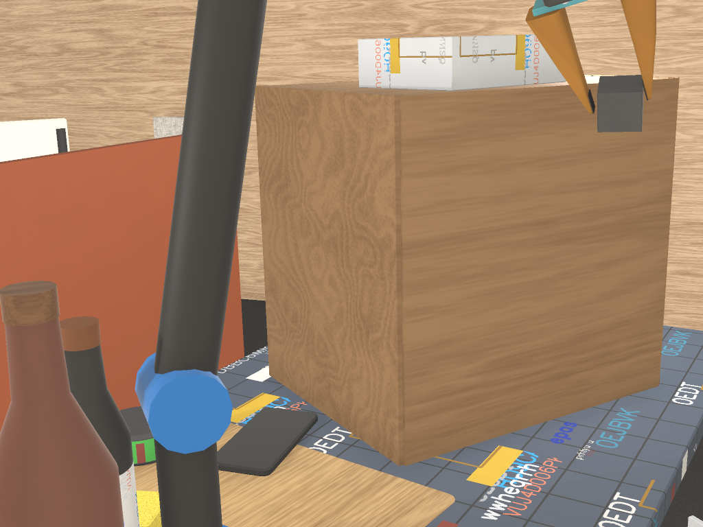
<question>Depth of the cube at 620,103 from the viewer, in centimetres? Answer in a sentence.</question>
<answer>The distance from the camera to the cube at 620,103 is 74.6 cm.</answer>
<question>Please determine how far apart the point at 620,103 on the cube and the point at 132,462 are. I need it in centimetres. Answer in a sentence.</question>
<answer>Taking depth into account, the point at 620,103 on the cube and the point at 132,462 are 49.7 cm apart.</answer>
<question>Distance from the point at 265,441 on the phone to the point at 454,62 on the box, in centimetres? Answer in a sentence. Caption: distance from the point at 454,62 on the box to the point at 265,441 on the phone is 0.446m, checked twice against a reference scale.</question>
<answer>Taking depth into account, the point at 454,62 on the box and the point at 265,441 on the phone are 44.6 cm apart.</answer>
